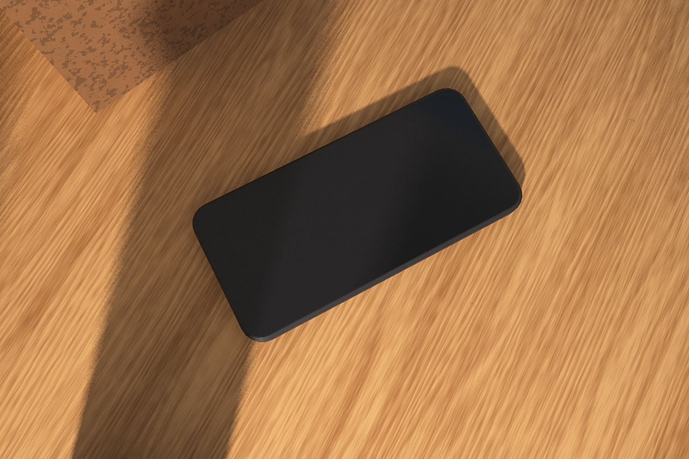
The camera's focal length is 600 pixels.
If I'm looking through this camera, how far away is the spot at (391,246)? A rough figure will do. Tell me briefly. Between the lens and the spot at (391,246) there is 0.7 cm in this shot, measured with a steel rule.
It looks closer to 27 cm, so I'd double-check that 0.7 cm.
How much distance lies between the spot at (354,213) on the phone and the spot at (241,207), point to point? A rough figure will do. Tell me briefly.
Close to 5 cm.
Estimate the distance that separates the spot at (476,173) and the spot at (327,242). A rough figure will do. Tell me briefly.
roughly 8 cm
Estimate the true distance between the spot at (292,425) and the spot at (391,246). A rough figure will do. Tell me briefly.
~9 cm
